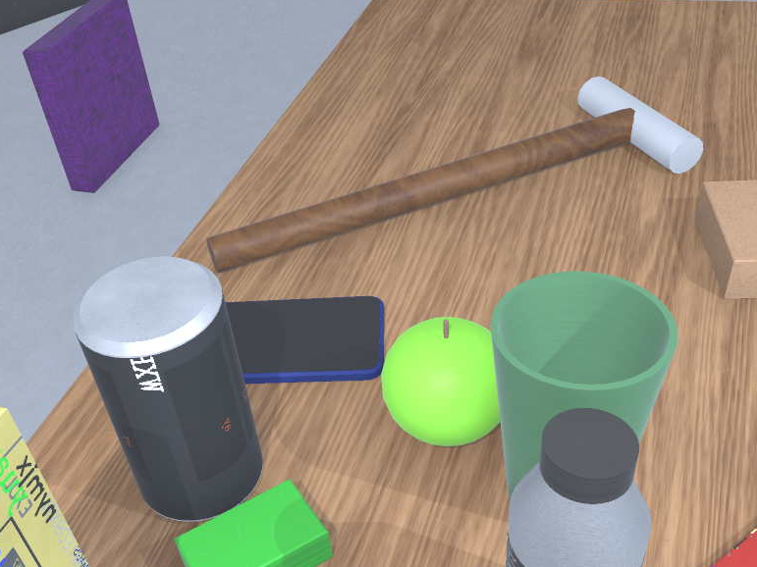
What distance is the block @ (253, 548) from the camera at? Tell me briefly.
Somewhere near 0.387 m.
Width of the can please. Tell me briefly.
About 0.062 m across.
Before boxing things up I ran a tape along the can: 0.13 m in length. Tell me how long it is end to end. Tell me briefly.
According to the information above, 0.13 m.
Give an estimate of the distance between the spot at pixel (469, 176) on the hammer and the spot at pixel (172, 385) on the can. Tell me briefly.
Straight line: 0.317 m.
